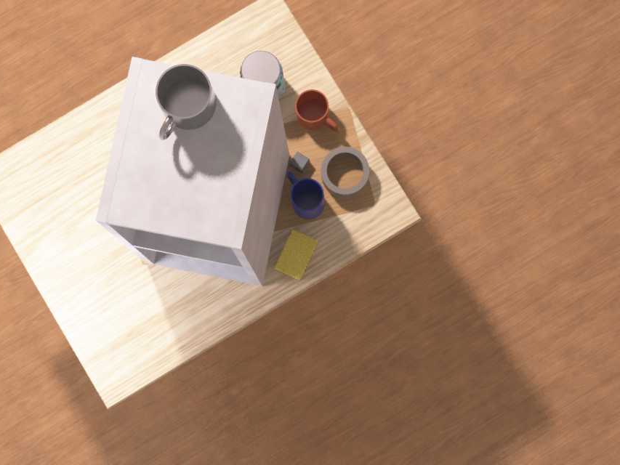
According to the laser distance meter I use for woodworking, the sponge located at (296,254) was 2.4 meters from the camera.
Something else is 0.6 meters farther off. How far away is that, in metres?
That comes to 3 meters.
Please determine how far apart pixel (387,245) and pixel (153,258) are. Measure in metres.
It comes to 0.72 meters.
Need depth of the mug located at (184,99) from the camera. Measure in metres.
The depth is 1.94 meters.
